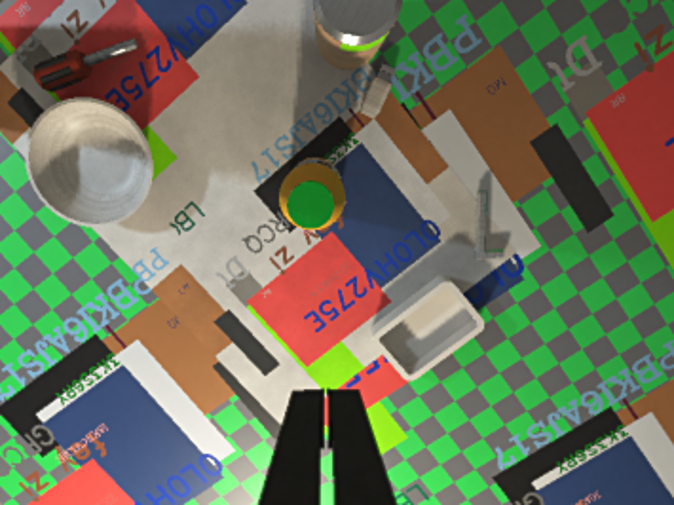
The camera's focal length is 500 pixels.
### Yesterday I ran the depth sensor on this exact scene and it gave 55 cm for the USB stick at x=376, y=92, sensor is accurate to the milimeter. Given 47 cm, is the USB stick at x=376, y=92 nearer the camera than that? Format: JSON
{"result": false}

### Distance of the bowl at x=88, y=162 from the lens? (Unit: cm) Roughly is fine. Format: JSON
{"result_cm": 57}

